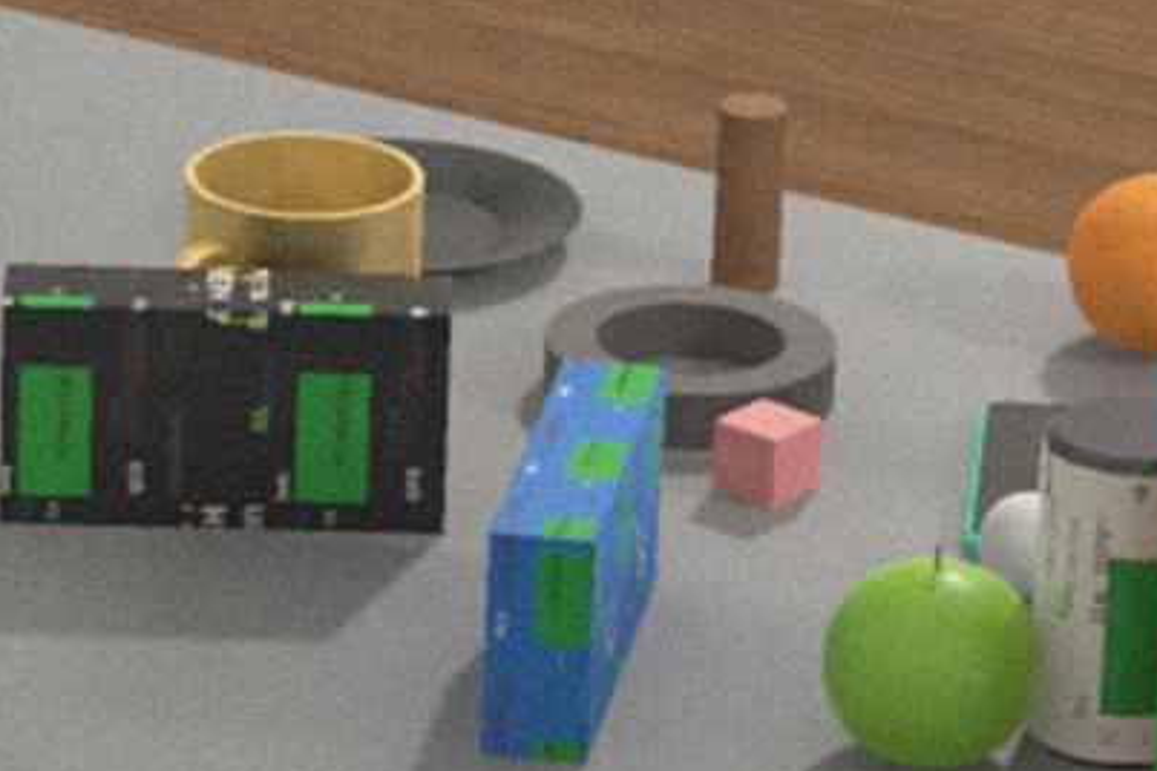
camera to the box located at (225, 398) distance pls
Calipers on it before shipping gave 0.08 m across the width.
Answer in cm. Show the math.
Real span = 8.0 cm, as given
Edges: (220, 526), (227, 270)
Apparent span = √((227 - 220)² + (526 - 270)²) = 256 px
Focal length ≈ 8910 px
Depth = focal length · real span / apparent span = 8910 · 8.0 / 256 = 278.4 cm
